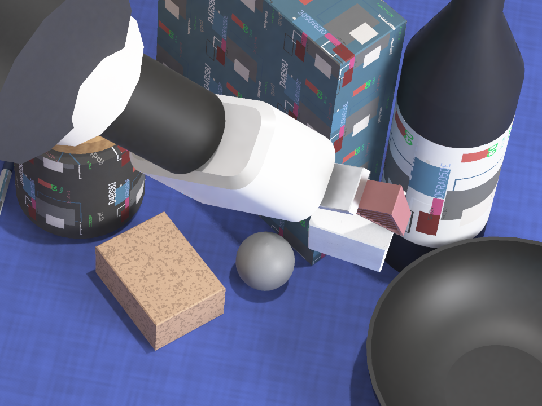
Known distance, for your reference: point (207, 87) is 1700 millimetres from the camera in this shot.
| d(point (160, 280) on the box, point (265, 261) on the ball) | 85 millimetres. |
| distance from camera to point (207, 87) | 1700 millimetres. |
